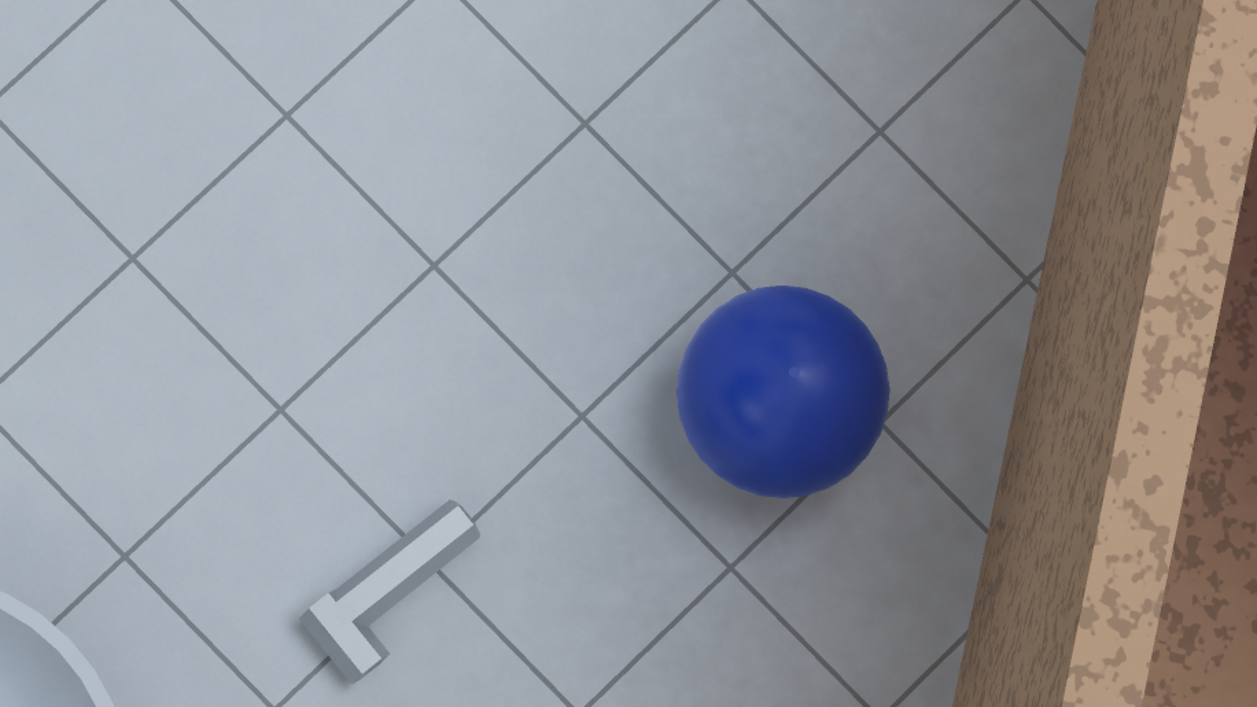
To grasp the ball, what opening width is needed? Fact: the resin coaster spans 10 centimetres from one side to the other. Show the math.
Depth ≈ 114.5 cm
Opposite edges: (693, 336), (871, 446)
Apparent size = √((871 − 693)² + (446 − 336)²) = 209 px
Focal length ≈ 6160 px
Real size = depth × apparent size / focal length = 114.5 × 209 / 6160 = 3.9 cm
